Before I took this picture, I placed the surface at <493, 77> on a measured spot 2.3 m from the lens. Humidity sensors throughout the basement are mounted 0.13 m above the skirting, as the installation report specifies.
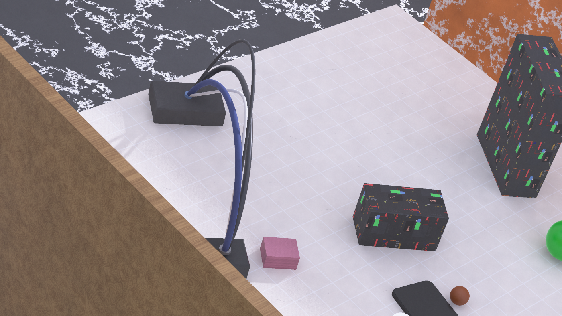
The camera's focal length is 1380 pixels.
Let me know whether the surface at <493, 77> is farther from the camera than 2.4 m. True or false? false
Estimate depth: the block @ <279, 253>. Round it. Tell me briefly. Seen from the camera, the block @ <279, 253> lies at a depth of 1.7 m.
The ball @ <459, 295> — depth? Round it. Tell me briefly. The ball @ <459, 295> has a depth from the camera of 1.7 m.
